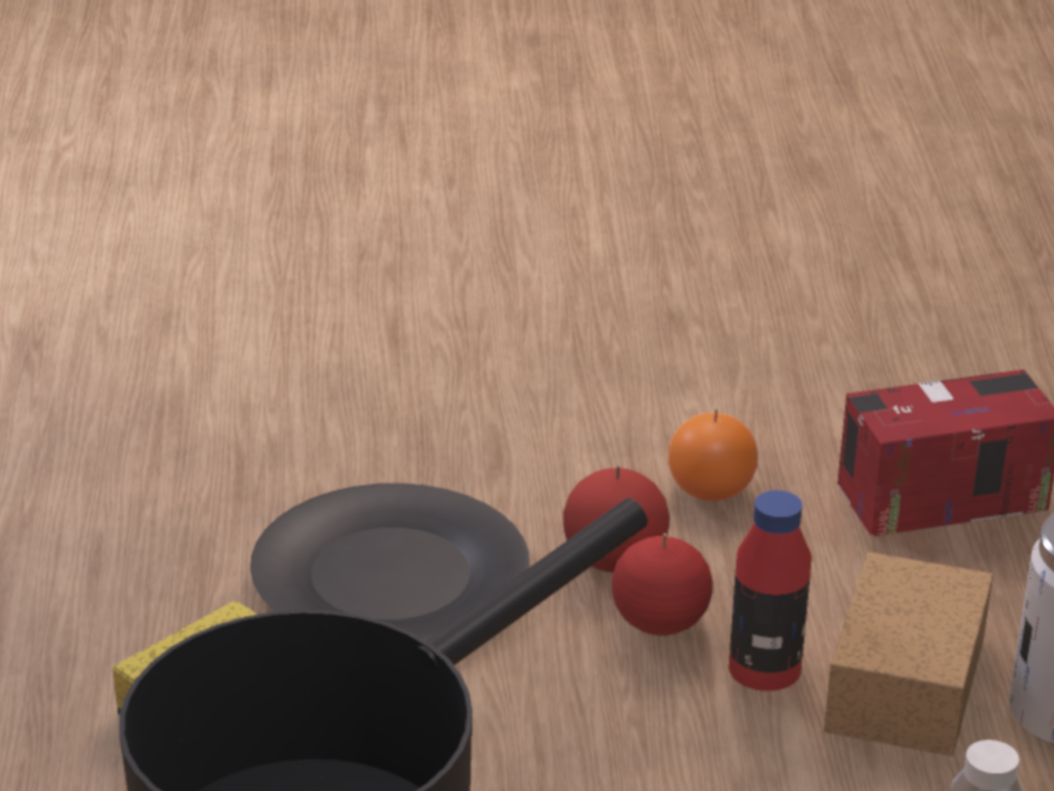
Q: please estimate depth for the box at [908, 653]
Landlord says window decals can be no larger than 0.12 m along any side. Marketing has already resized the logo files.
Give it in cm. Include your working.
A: True size ~ 8.7 cm
Endpoints: (839, 639), (976, 665)
Apparent size = sqrt((976 - 839)**2 + (665 - 639)**2) = 139 px
Focal length ~ 2560 px
Depth = focal length * true size / apparent size = 2560 * 8.7 / 139 = 160.2 cm
